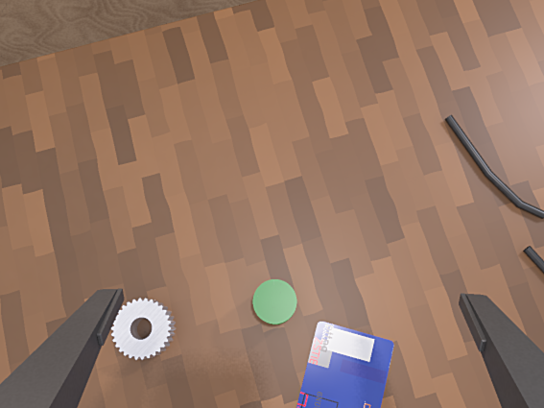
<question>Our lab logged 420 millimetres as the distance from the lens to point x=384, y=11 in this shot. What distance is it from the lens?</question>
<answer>420 millimetres</answer>
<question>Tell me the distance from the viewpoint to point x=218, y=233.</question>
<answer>381 millimetres</answer>
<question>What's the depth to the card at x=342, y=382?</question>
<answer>354 millimetres</answer>
